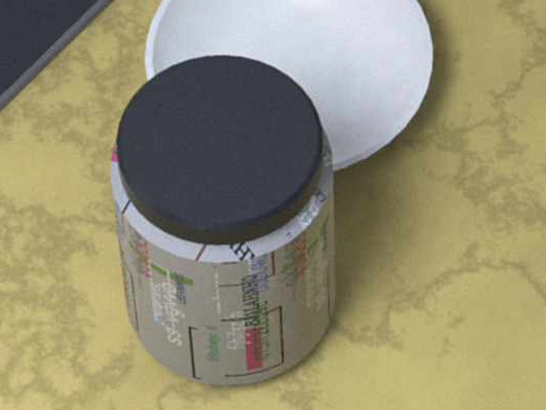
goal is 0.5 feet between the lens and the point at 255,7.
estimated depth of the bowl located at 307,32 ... 5 feet
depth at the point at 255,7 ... 5 feet
